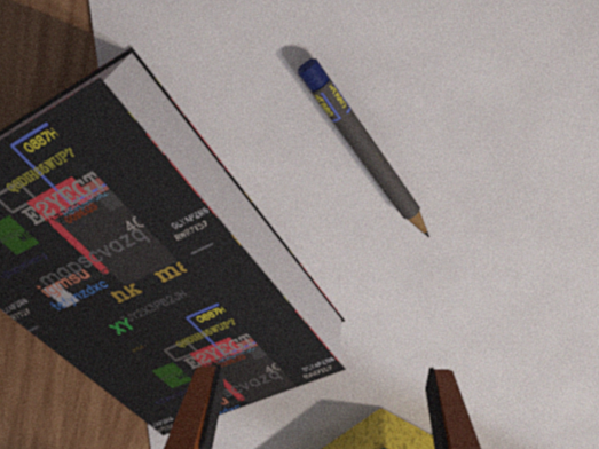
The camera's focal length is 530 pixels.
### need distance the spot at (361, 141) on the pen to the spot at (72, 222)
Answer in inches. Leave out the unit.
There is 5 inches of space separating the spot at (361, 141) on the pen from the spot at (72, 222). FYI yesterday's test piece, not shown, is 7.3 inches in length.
5

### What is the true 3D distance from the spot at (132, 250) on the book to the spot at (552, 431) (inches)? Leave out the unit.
12.1

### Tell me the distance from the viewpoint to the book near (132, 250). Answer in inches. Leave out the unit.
9.4

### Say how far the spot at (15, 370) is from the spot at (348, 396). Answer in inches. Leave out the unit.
8.4

